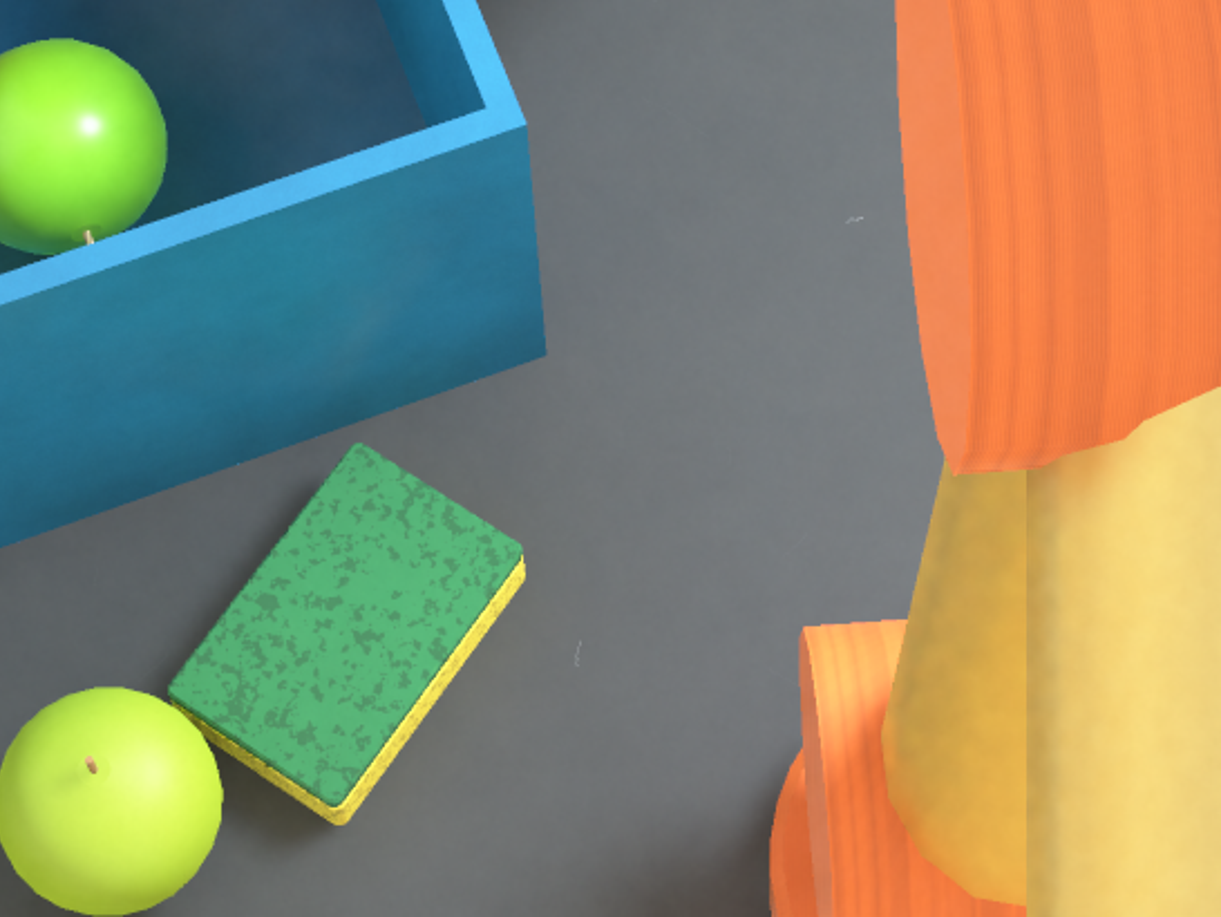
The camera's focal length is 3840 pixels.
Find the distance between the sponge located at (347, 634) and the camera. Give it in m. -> 1.21 metres
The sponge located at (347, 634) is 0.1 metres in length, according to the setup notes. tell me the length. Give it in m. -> 0.1 metres
